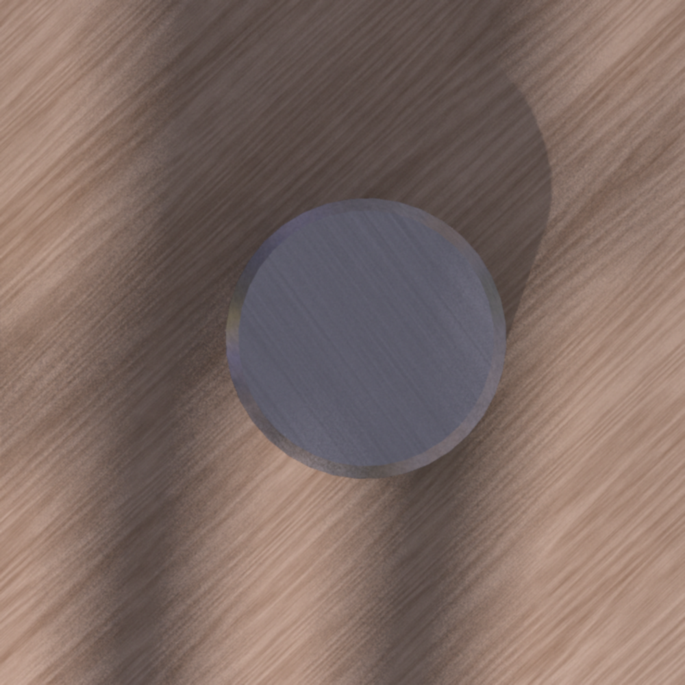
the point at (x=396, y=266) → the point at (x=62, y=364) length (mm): 114
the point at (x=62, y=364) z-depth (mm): 734
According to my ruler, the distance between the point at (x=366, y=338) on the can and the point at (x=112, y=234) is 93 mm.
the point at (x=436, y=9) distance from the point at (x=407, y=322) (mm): 106
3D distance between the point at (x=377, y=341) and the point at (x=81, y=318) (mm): 99
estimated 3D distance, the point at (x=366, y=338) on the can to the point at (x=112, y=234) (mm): 93
